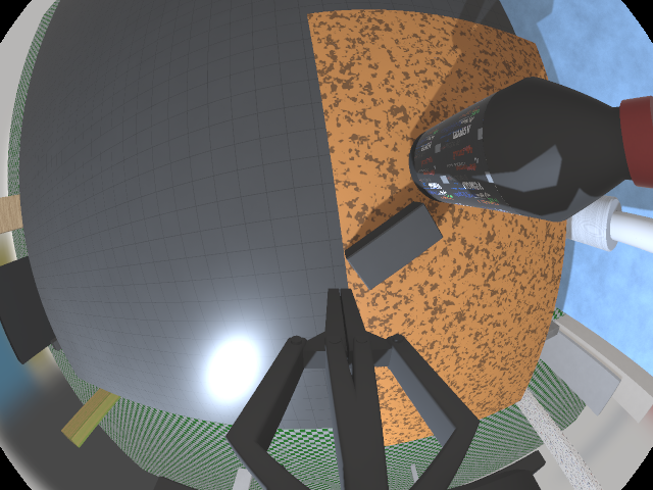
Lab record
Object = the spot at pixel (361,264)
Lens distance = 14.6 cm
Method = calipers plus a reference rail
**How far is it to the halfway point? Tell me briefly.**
That would be 7.3 cm.

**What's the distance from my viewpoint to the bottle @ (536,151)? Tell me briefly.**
4.6 cm.

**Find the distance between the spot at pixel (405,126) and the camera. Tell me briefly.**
14.5 cm.

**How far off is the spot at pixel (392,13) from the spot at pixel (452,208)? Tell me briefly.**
16.7 cm

